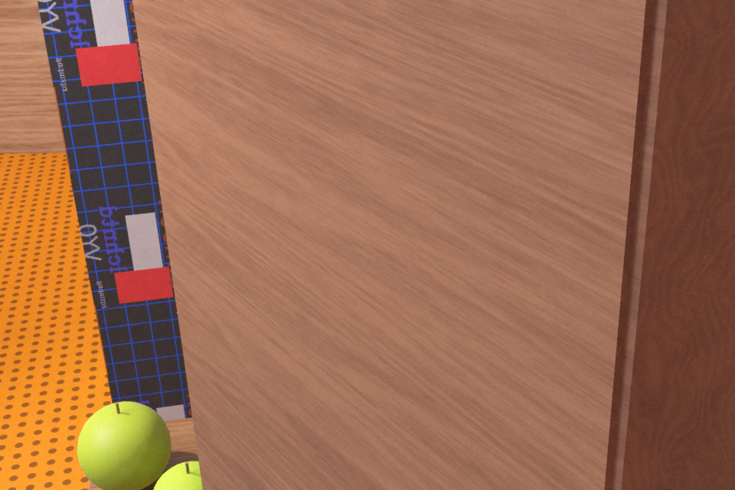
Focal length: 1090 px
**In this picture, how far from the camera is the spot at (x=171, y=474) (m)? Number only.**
0.861

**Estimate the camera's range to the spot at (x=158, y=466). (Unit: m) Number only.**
0.912

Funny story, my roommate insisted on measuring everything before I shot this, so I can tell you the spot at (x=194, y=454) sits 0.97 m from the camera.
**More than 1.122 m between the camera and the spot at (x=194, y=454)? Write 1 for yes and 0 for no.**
0

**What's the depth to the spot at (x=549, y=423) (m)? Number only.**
0.42

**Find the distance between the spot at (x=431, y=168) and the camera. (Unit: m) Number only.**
0.433

